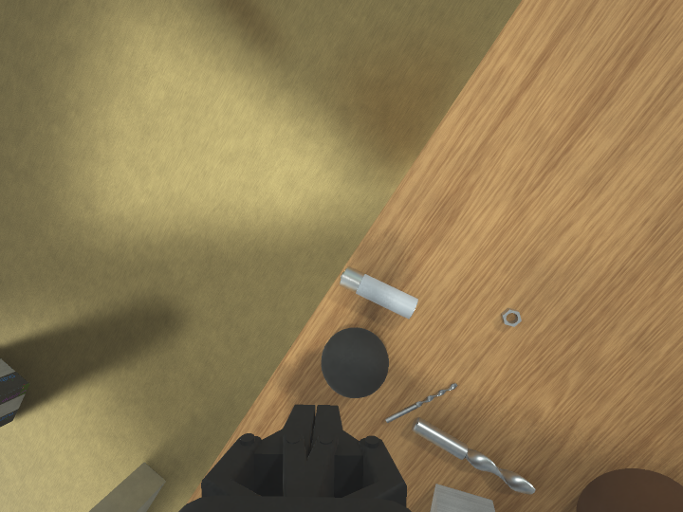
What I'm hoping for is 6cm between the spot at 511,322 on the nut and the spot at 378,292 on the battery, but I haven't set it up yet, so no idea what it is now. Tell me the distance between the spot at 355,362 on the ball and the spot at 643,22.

24cm.

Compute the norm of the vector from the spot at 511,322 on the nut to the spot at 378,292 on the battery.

8cm.

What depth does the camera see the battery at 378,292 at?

22cm.

